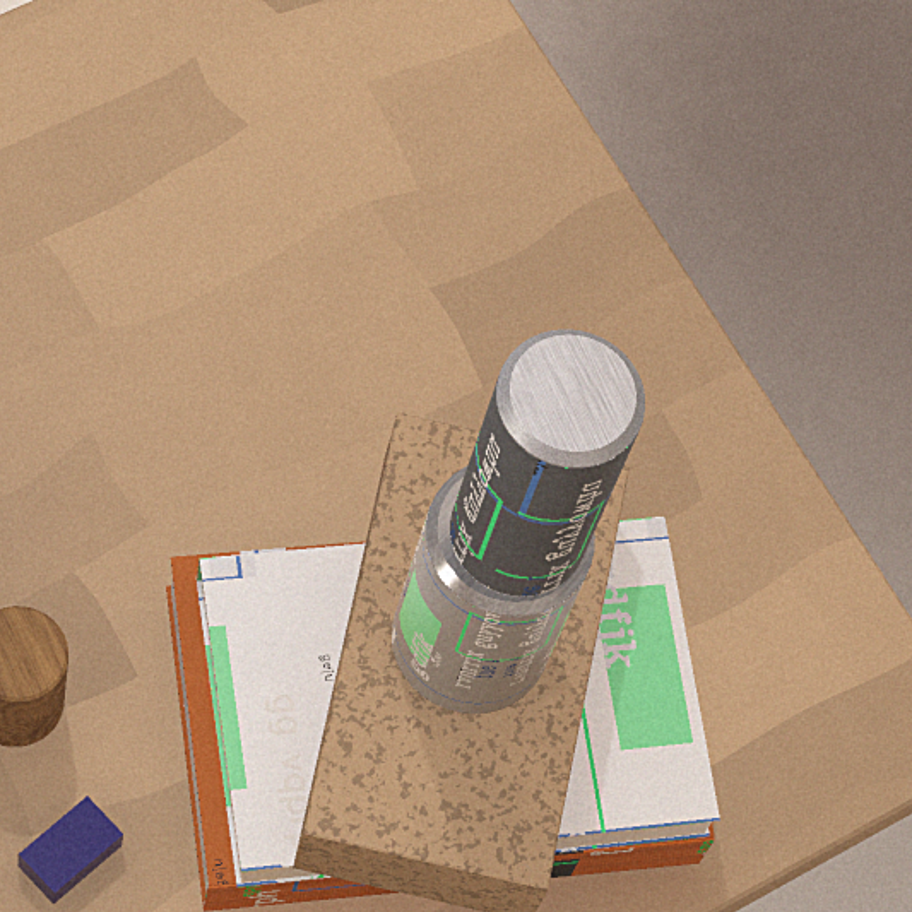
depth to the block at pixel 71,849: 1.54 m
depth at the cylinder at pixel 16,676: 1.52 m
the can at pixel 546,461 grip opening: 0.05 m
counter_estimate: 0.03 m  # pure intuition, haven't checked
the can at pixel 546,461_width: 0.05 m
